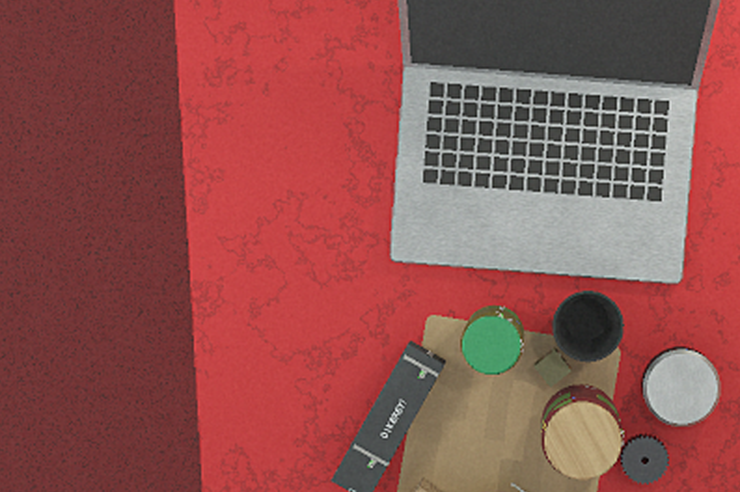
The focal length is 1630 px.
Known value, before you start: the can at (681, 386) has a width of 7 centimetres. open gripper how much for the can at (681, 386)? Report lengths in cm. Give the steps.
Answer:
Real size = 7.0 cm, as given
No estimate is needed, so the answer is 7.0 cm.
